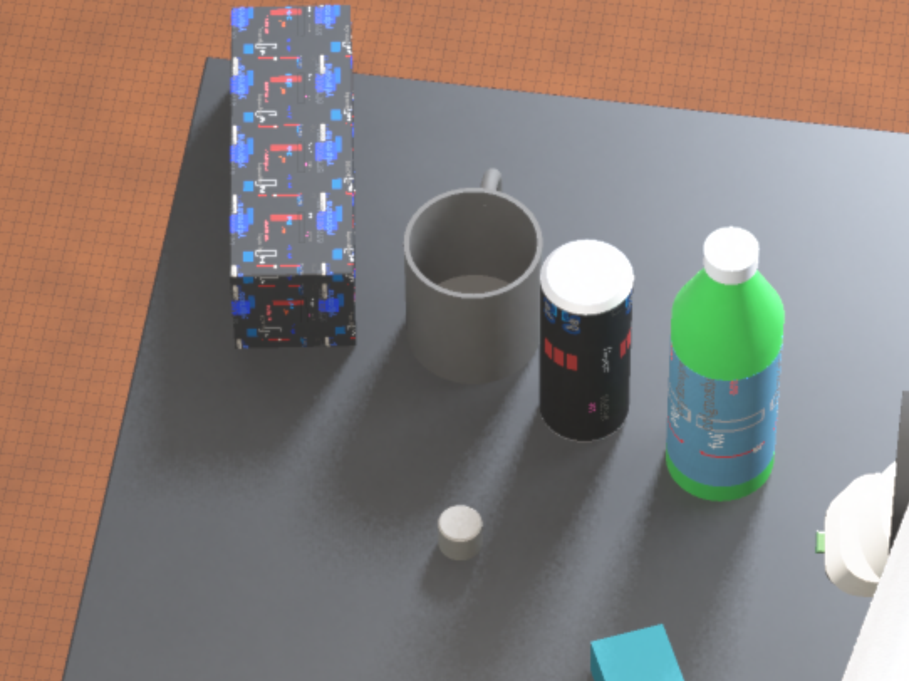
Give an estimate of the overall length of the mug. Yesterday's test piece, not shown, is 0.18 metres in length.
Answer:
It comes to about 0.12 metres.
